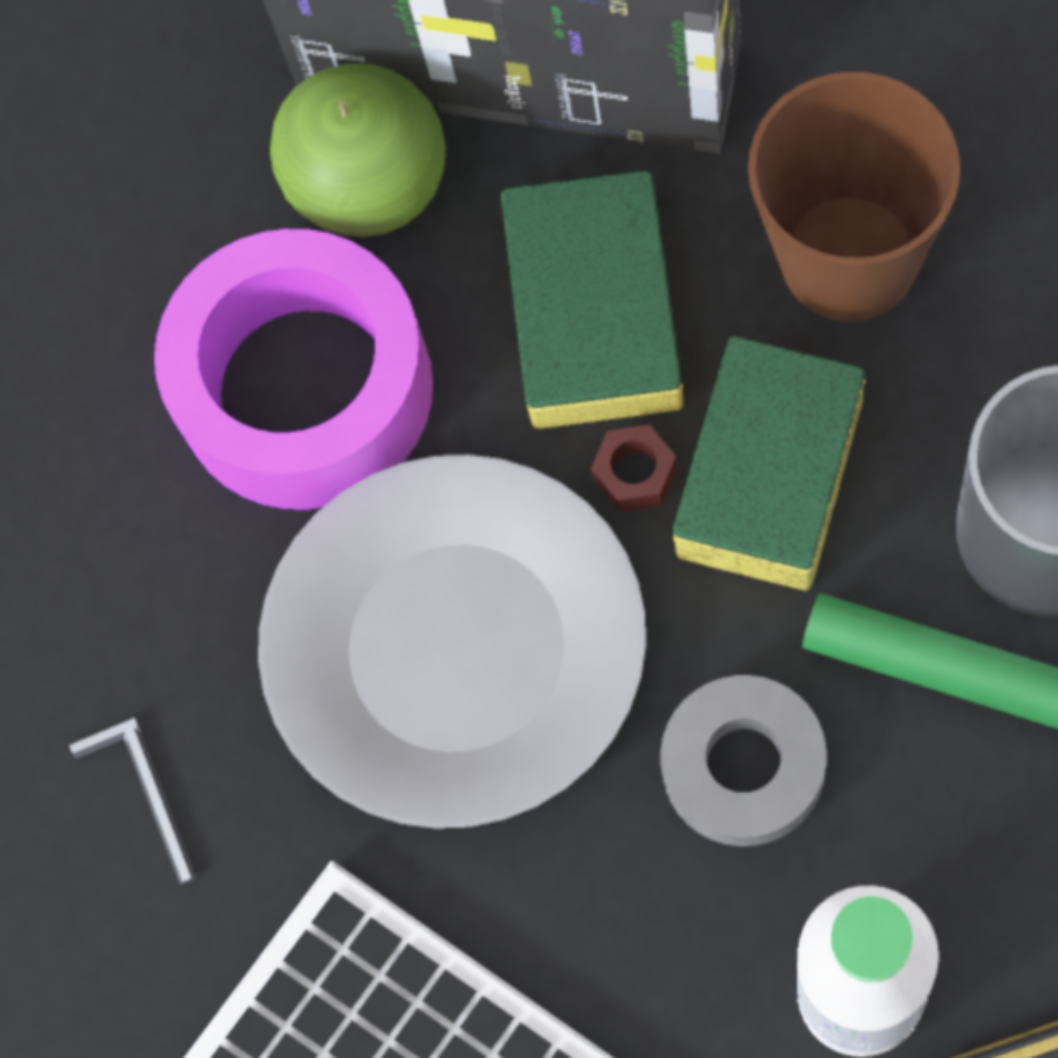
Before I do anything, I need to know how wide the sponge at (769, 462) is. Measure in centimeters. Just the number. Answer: 6.3
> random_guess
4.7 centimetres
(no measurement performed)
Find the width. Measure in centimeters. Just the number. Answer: 6.3
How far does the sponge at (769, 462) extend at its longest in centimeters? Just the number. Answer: 9.9
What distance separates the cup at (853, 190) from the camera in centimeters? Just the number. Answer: 118.8
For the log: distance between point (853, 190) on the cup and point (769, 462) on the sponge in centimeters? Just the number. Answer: 14.7
